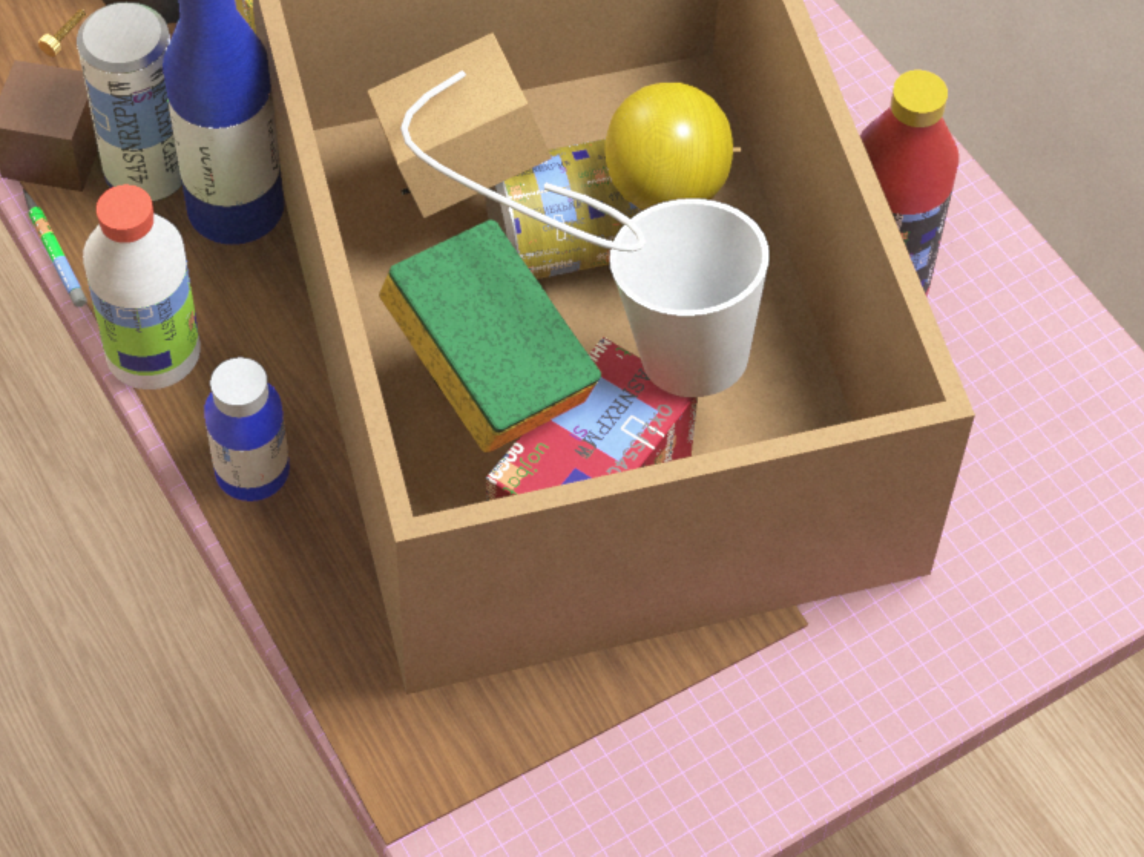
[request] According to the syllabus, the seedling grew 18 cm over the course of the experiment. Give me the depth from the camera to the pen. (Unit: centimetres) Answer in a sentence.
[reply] The distance from the camera to the pen is 156cm.
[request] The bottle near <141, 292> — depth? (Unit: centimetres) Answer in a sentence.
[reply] In camera coordinates, the bottle near <141, 292> has a depth of 143cm.
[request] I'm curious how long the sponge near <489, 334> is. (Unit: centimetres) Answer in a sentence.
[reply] The overall length of the sponge near <489, 334> works out to 12cm.
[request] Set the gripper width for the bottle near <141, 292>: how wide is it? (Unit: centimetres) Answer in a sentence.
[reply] The width of the bottle near <141, 292> is 5cm.
